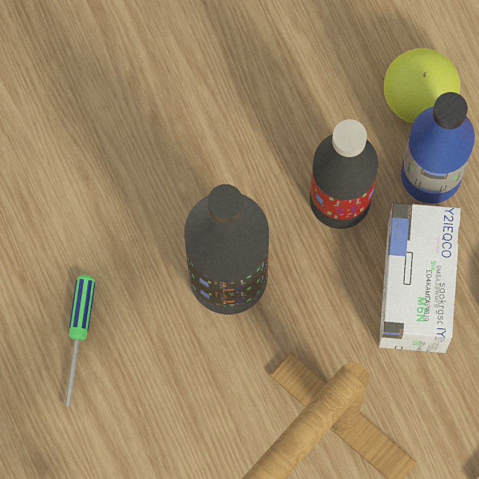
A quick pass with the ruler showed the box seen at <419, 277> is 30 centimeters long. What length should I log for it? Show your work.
Actual span ≈ 30.0 cm (from the question)
No estimate is needed, so the answer is 30.0 cm.
